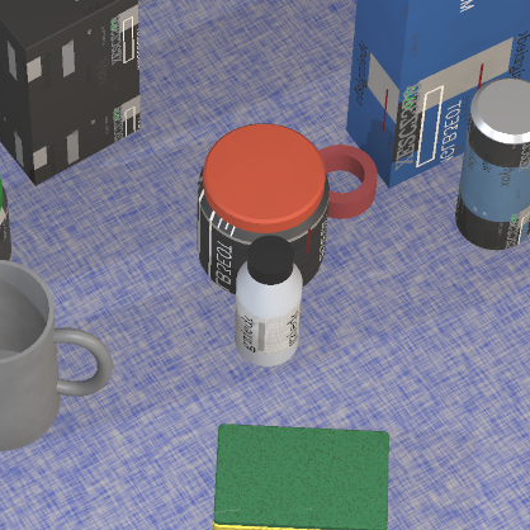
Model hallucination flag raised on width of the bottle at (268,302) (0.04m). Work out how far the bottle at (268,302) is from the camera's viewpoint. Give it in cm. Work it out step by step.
Real size: about 4.2 cm
Edge pixels: (235, 299), (300, 301)
Size in pixels = sqrt((300 - 235)^2 + (301 - 299)^2) = 65 px
Focal length: about 2950 px
Depth = focal length * real size / size in pixels = 2950 * 4.2 / 65 = 190.6 cm
